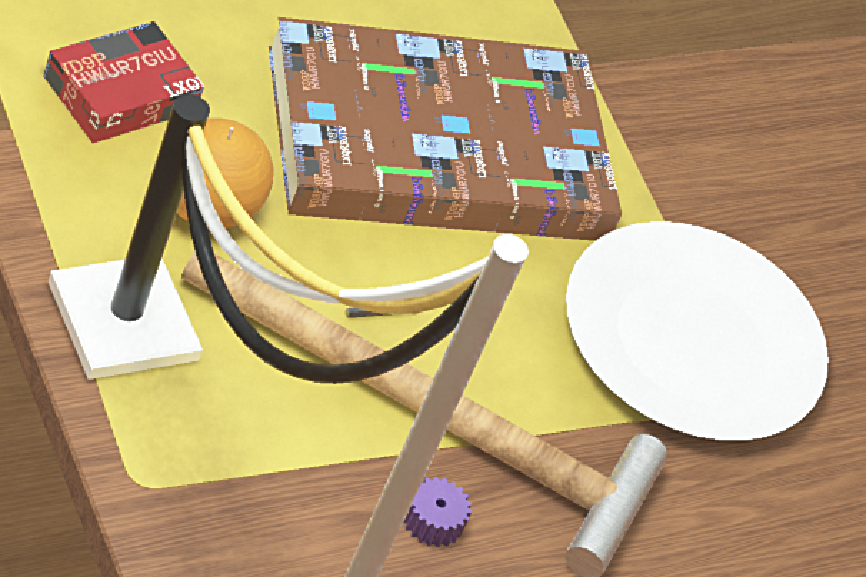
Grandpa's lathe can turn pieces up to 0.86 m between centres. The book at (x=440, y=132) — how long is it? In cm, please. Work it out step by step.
Distance ~ 196.4 cm
Endpoints: (276, 115), (605, 143)
Size in the image = sqrt((605 - 276)**2 + (143 - 115)**2) = 330 px
Focal length ~ 2780 px
Physical size = distance * size in the image / focal length = 196.4 * 330 / 2780 = 23.3 cm
